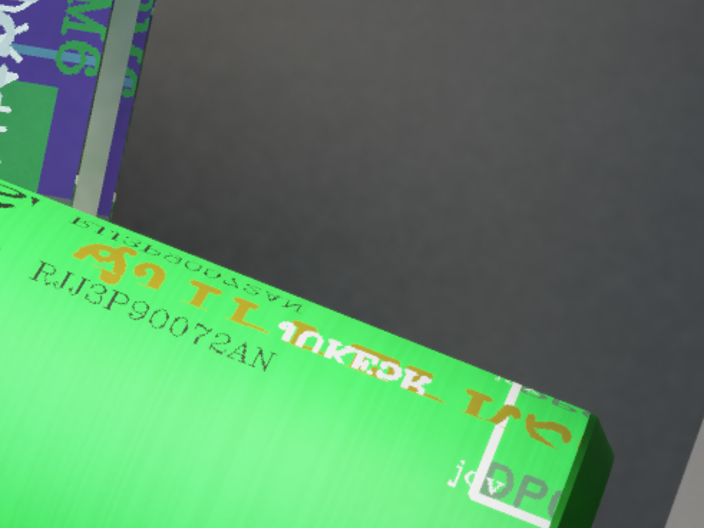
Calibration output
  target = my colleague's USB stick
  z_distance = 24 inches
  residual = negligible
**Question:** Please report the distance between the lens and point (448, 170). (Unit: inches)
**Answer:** The distance between the lens and point (448, 170) is 22 inches.

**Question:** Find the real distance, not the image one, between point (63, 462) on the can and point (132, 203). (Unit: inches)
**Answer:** In the real scene, point (63, 462) on the can and point (132, 203) are separated by 6 inches, point to point.

